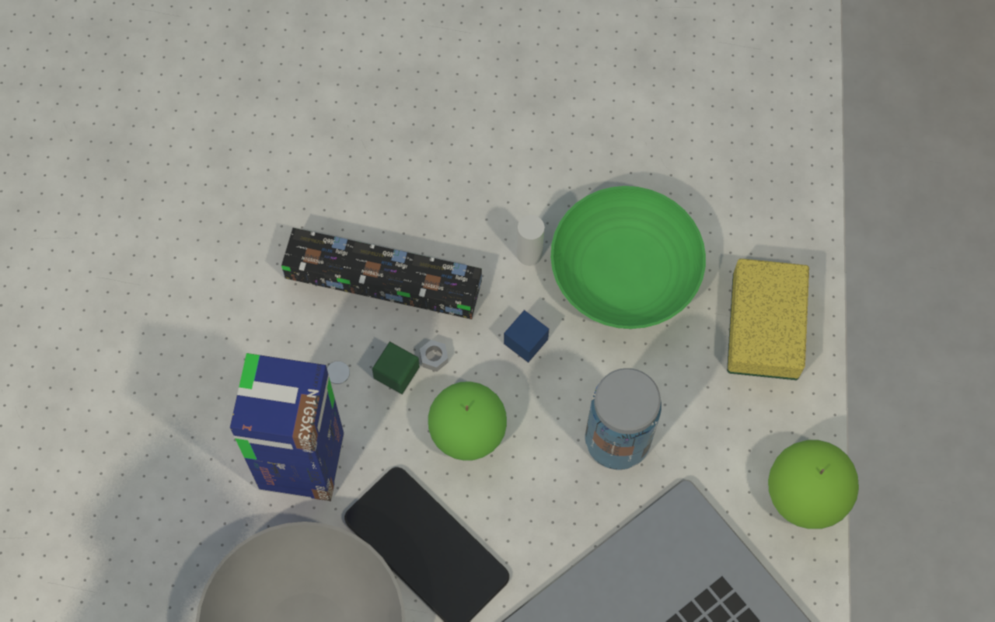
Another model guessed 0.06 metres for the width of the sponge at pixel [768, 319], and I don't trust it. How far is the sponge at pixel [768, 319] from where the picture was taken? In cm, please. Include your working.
Actual size ≈ 7.4 cm
Endpoints: (730, 317), (806, 321)
Size in the image = √((806 − 730)² + (321 − 317)²) = 76 px
Focal length ≈ 1690 px
Distance = focal length × actual size ÷ size in the image = 1690 × 7.4 ÷ 76 = 164.6 cm
